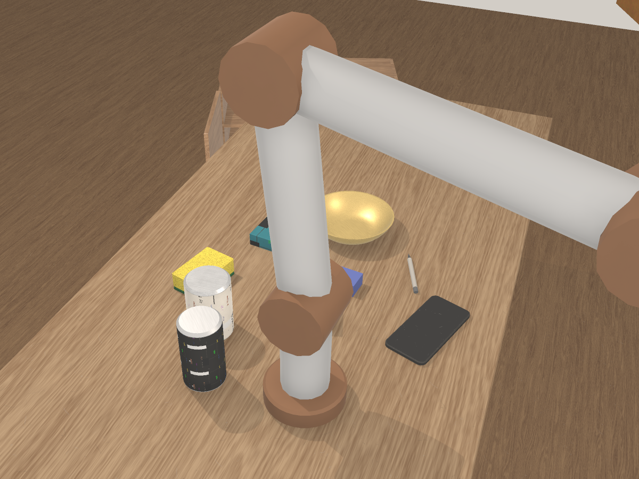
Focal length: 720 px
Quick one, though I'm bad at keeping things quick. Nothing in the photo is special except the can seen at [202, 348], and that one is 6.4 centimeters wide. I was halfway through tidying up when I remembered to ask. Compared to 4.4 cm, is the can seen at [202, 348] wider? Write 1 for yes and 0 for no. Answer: 1
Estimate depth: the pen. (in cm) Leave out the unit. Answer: 130.3
